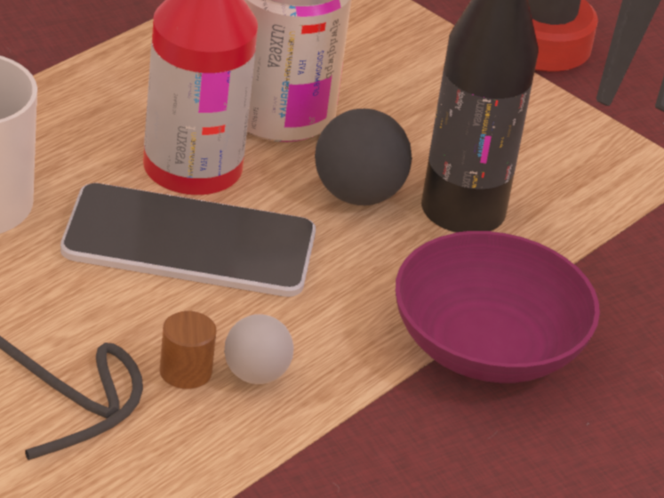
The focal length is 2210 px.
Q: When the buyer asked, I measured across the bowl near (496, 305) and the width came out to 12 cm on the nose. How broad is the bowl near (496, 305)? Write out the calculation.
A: Actual size = 12.0 cm (as stated)
Answer: 12.0 cm
